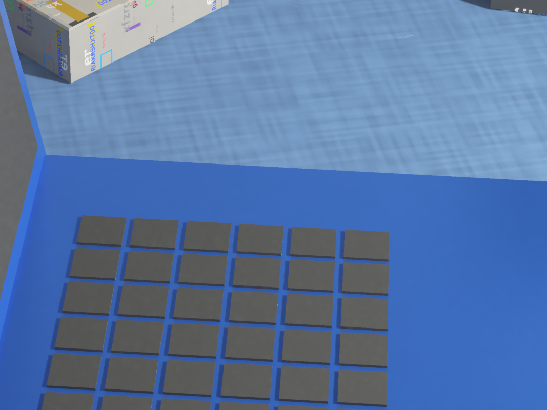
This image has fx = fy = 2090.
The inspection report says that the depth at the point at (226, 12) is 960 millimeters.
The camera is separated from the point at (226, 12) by 960 millimeters.
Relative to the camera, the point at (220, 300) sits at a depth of 773 millimeters.
